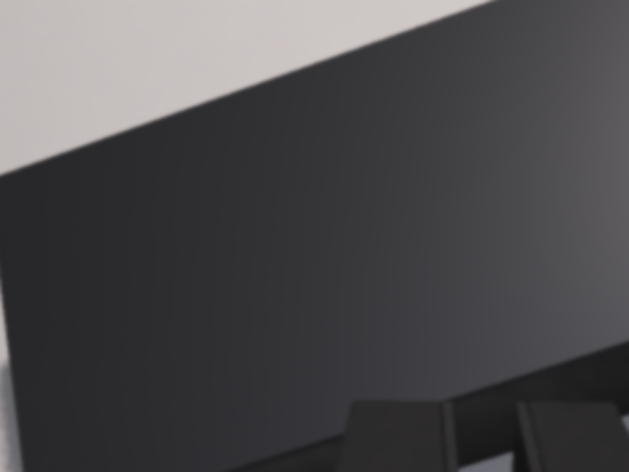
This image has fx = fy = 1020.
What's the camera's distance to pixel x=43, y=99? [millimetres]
~253 millimetres.

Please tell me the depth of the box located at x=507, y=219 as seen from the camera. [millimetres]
~158 millimetres.

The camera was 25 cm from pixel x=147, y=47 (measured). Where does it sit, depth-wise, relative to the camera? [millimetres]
250 millimetres.

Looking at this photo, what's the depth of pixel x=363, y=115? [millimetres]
~173 millimetres.

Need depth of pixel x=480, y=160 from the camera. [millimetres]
~163 millimetres.

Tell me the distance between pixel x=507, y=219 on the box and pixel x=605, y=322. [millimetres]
~23 millimetres.

